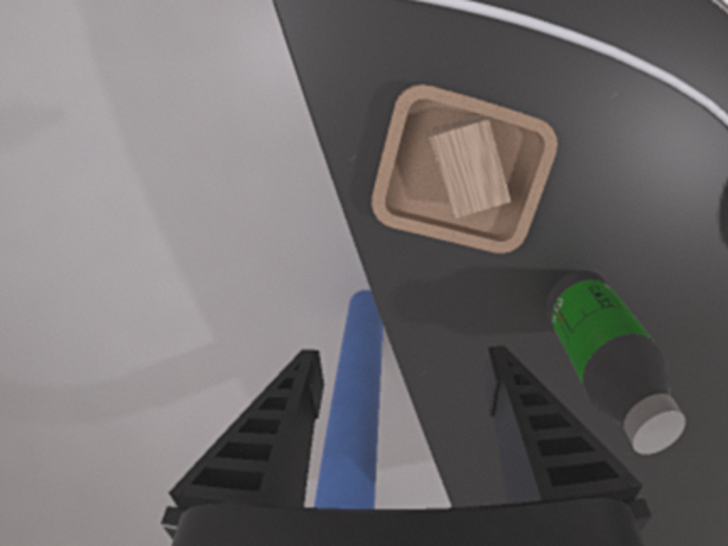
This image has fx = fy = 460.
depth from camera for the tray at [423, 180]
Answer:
Approximately 0.27 m
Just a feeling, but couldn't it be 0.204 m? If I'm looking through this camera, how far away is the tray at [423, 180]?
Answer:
Approximately 0.27 m
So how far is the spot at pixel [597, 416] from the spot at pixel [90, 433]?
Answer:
Approximately 1.768 m
